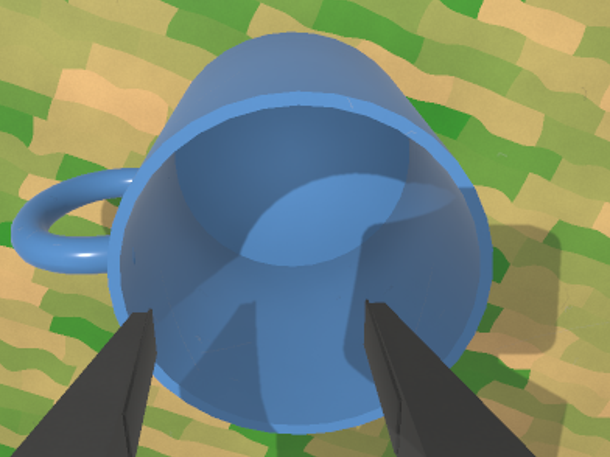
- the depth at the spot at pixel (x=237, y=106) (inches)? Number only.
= 5.5
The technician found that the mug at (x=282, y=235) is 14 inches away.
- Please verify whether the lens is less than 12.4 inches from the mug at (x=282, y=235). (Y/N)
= N.
